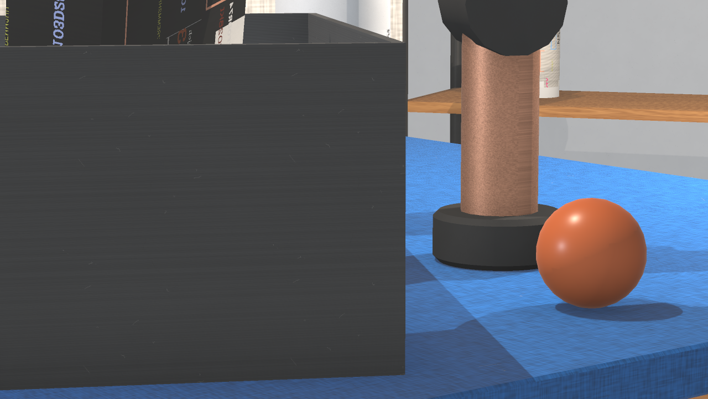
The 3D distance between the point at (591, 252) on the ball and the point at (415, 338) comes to 12.2 centimeters.
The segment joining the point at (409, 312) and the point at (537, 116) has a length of 21.4 centimeters.
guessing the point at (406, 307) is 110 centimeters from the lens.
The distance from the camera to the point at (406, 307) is 103.9 centimeters.
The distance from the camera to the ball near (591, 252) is 100 centimeters.
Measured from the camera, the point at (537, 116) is 117.1 centimeters away.
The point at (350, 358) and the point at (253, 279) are 6.5 centimeters apart.
